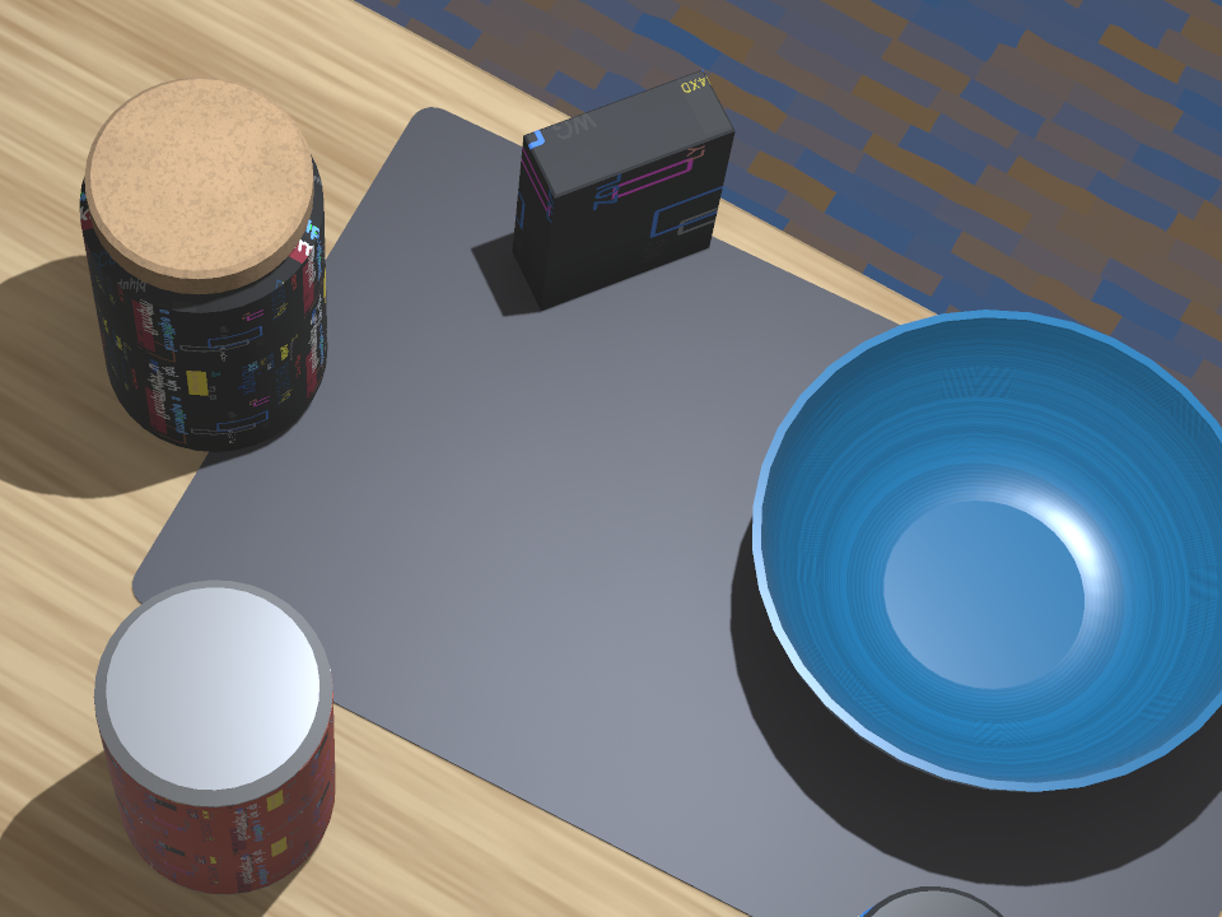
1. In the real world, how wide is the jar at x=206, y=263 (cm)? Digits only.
7.6
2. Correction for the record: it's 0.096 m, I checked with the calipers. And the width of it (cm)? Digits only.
9.6
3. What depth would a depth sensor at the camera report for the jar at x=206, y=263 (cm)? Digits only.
125.7
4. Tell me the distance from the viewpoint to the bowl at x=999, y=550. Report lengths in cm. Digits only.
139.7
